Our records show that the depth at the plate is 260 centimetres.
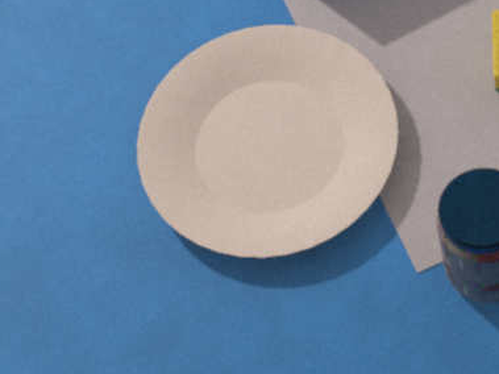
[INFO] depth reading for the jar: 237 centimetres
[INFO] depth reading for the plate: 260 centimetres
